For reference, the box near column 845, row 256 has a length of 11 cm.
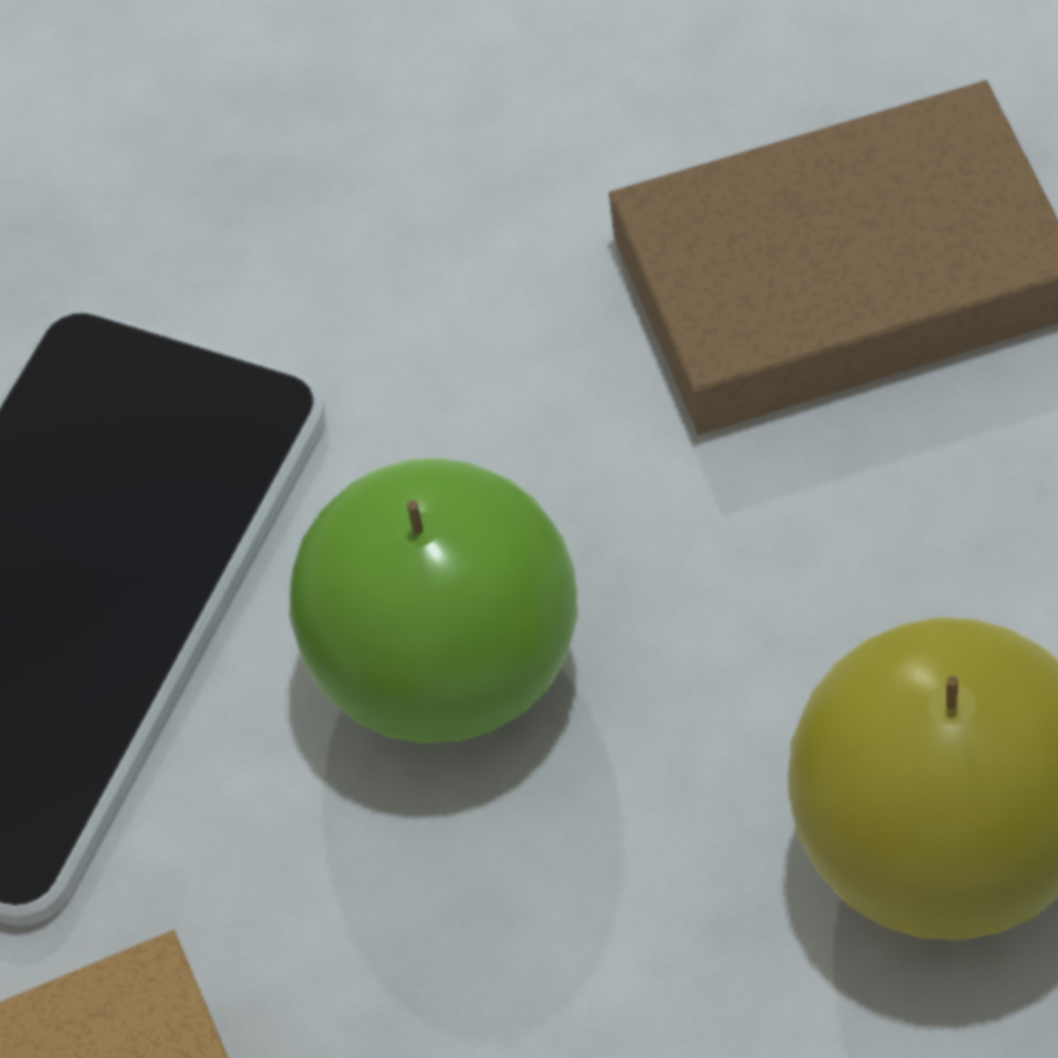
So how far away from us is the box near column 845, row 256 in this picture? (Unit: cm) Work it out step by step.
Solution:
True size ≈ 11.0 cm, as given
Opposite edges: (647, 315), (1043, 192)
Size in pixels = √((1043 − 647)² + (315 − 192)²) = 415 px
Focal length ≈ 3300 px
Distance = focal length × true size ÷ size in pixels = 3300 × 11.0 ÷ 415 = 87.5 cm
